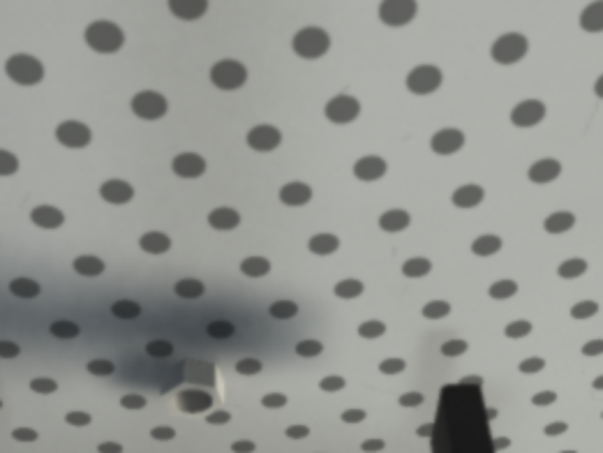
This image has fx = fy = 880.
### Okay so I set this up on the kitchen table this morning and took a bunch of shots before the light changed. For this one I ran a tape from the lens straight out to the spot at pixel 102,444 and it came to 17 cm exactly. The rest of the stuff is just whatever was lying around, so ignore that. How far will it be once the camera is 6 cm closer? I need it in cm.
11

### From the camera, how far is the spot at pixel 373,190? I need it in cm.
12.9

